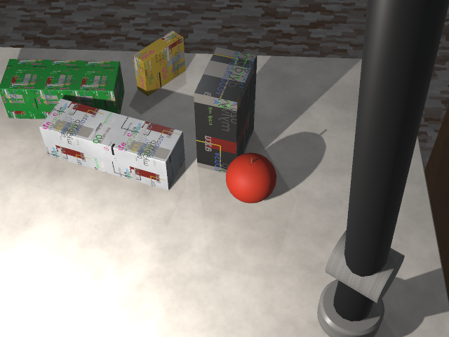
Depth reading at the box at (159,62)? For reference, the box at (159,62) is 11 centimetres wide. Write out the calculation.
Physical size ~ 11.0 cm (given)
Edge pixels: (136, 78), (183, 48)
Size in the image = sqrt((183 - 136)**2 + (78 - 48)**2) = 56 px
Focal length ~ 660 px
Distance = focal length * physical size / size in the image = 660 * 11.0 / 56 = 129.6 cm
